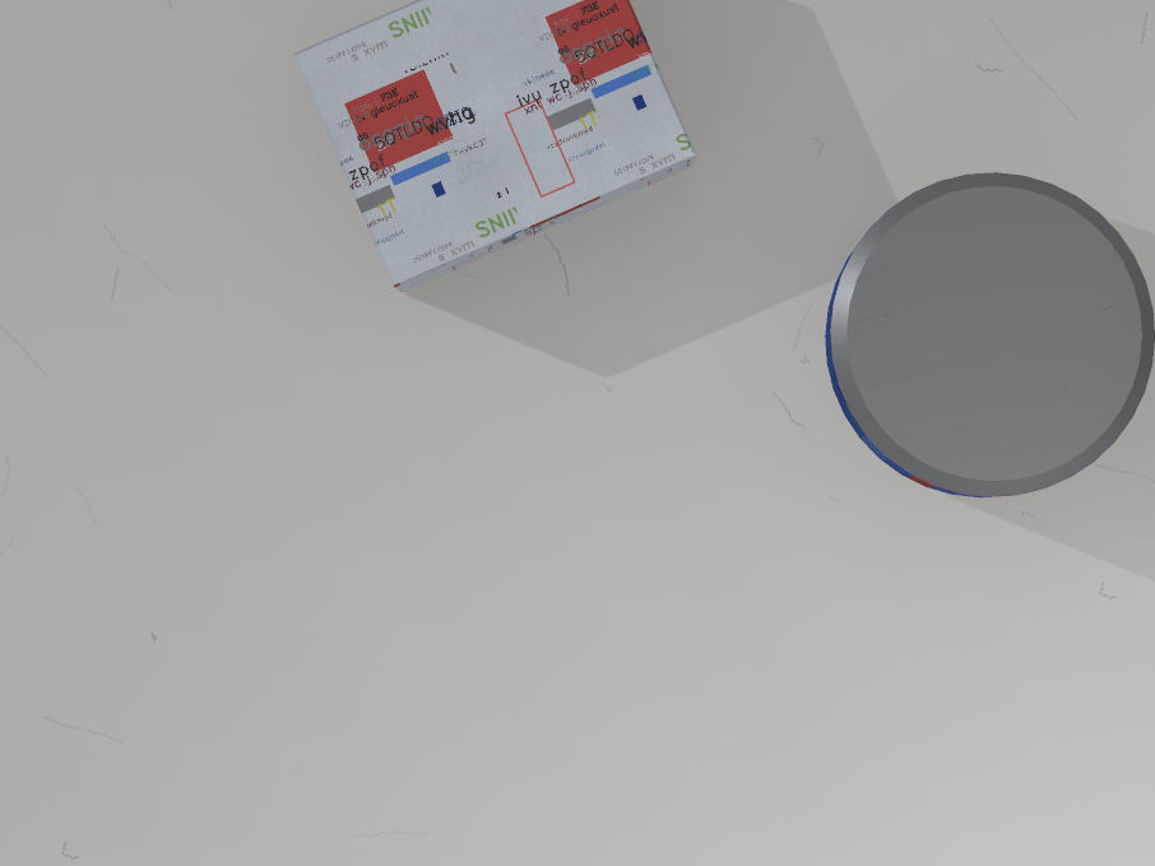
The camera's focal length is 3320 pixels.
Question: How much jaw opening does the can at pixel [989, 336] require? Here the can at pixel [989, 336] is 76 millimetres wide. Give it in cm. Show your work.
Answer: Real span = 7.6 cm, as given
Answer: 7.6 cm
